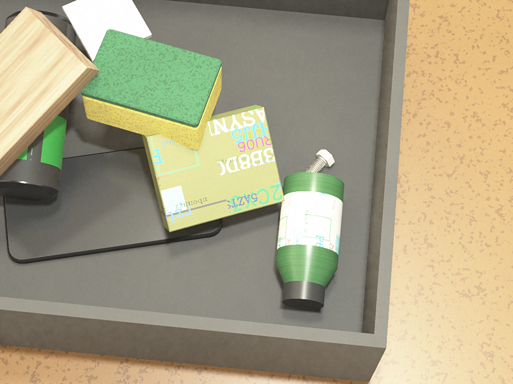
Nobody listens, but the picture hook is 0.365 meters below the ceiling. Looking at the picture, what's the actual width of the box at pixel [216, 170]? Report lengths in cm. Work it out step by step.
Distance from the camera ≈ 84.8 cm
Edges: (154, 183), (273, 152)
Apparent size = sqrt((273 - 154)^2 + (183 - 152)^2) = 123 px
Focal length ≈ 1180 px
True size = distance from the camera * apparent size / focal length = 84.8 * 123 / 1180 = 8.8 cm
